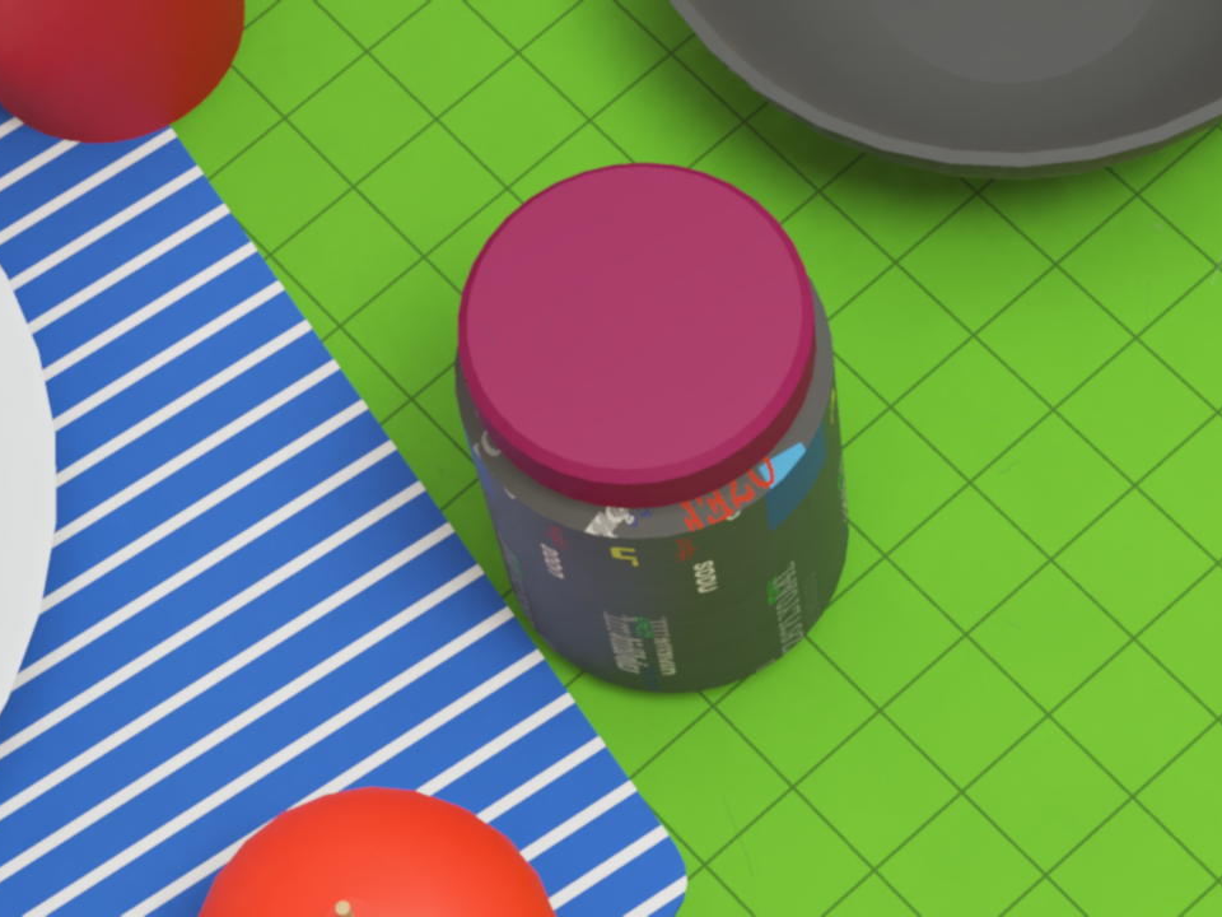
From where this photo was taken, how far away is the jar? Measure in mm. 701mm.
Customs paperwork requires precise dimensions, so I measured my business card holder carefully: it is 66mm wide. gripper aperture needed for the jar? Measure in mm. 67mm.
